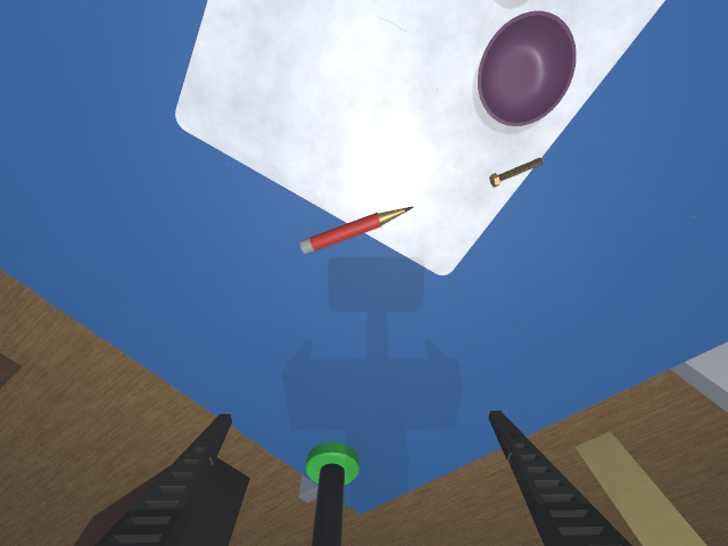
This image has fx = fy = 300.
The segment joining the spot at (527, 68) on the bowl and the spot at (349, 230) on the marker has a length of 23 cm.
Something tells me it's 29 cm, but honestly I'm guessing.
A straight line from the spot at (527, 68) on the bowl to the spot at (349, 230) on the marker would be 23 cm long.
